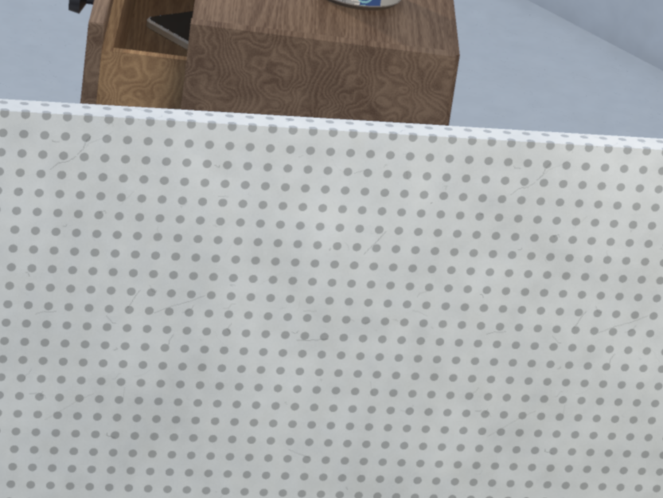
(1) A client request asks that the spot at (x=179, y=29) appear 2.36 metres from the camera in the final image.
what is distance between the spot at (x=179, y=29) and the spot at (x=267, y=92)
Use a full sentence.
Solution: A straight line from the spot at (x=179, y=29) to the spot at (x=267, y=92) would be 0.34 metres long.
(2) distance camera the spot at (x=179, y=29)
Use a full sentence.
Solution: The distance from the camera to the spot at (x=179, y=29) is 2.42 metres.
